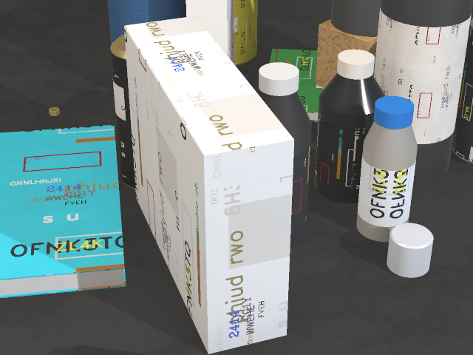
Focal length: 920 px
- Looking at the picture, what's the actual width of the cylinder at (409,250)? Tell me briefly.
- The physical width of the cylinder at (409,250) comes out to 3.2 cm.
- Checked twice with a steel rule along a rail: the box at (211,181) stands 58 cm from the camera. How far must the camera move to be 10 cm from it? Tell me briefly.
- It works out to 48 cm.
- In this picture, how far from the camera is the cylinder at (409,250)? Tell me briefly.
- The camera is separated from the cylinder at (409,250) by 71.5 cm.
